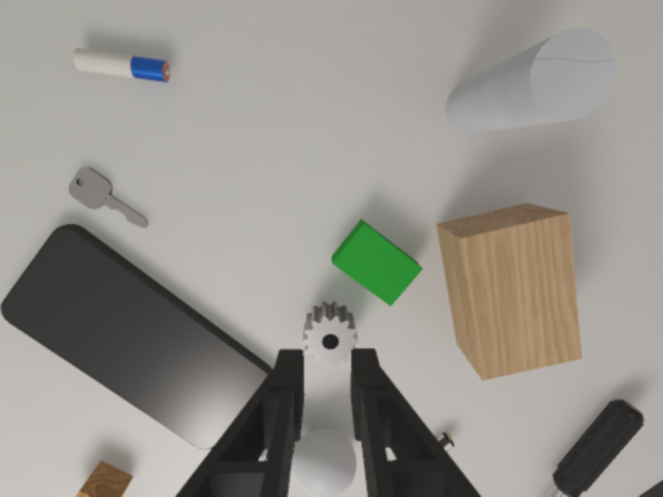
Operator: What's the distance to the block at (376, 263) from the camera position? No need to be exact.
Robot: The camera is 21 cm from the block at (376, 263).
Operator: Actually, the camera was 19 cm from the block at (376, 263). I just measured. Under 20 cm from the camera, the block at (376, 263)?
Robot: Yes
